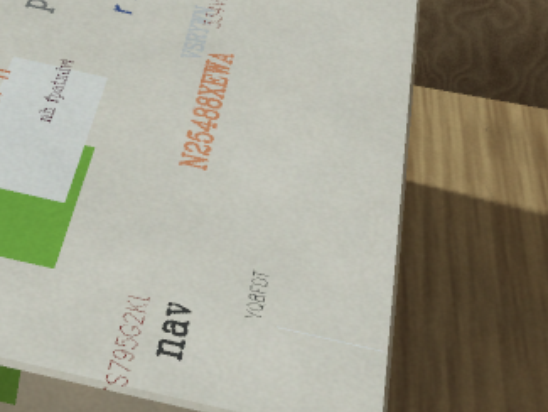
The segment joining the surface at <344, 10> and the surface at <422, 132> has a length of 0.096 metres.
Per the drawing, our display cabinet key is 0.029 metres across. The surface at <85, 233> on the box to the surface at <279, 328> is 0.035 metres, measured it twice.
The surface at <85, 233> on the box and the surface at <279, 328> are 0.035 metres apart.
